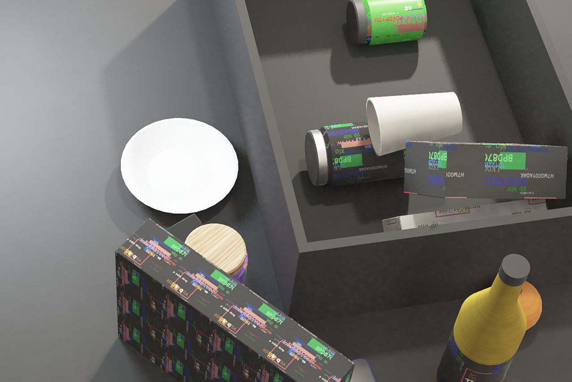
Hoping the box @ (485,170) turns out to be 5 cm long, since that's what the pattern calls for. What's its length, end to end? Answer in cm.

about 20 cm

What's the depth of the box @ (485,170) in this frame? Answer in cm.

about 164 cm

